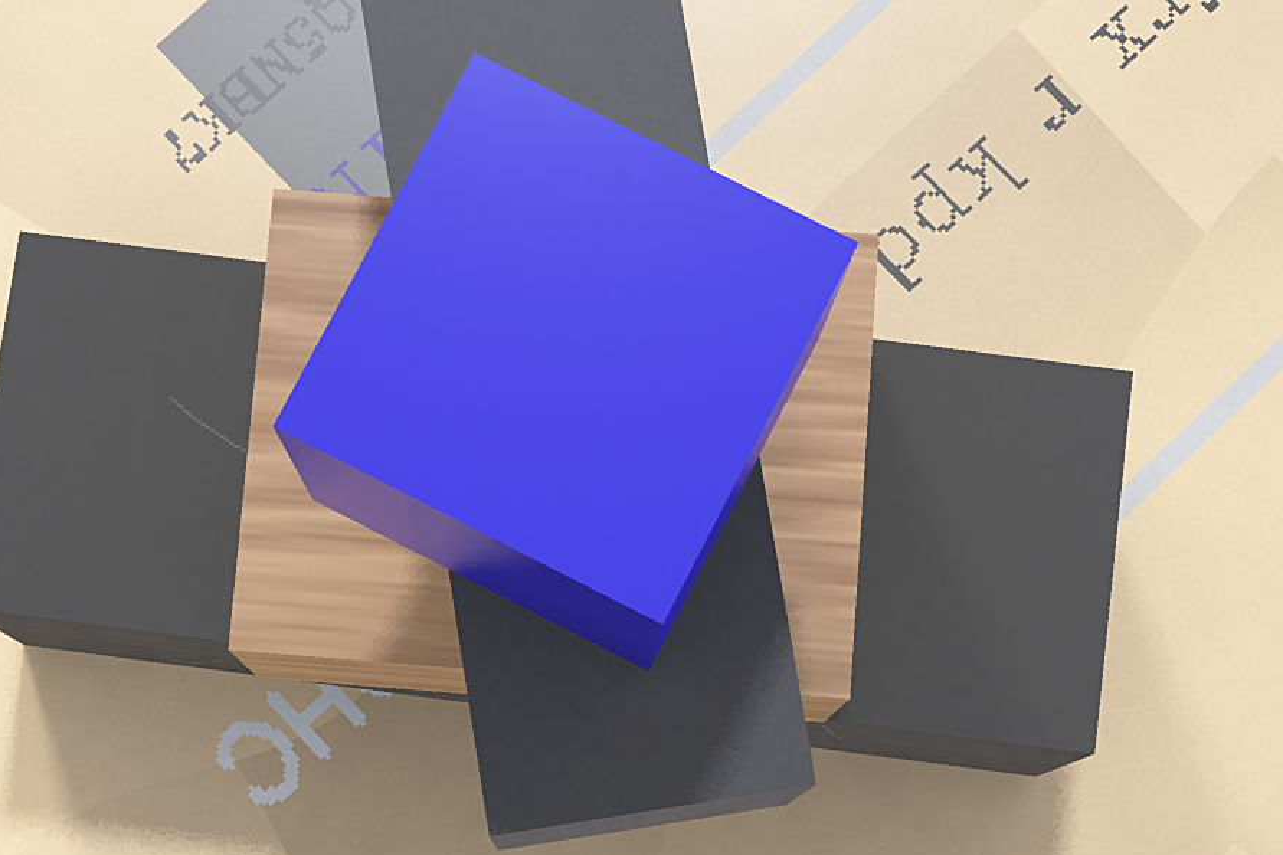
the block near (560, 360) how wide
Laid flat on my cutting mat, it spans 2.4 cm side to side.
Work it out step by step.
Actual size = 2.4 cm (given)
Answer: 2.4 cm
